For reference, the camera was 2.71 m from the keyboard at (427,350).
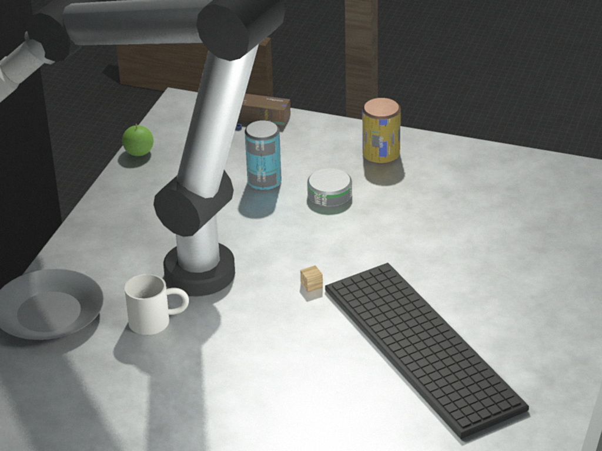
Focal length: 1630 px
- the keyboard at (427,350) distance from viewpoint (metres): 2.71
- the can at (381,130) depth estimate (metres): 3.13
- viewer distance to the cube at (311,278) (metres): 2.86
